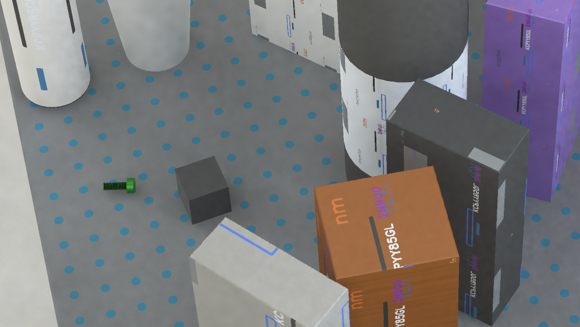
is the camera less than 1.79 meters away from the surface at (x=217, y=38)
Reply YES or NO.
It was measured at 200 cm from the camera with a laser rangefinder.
NO

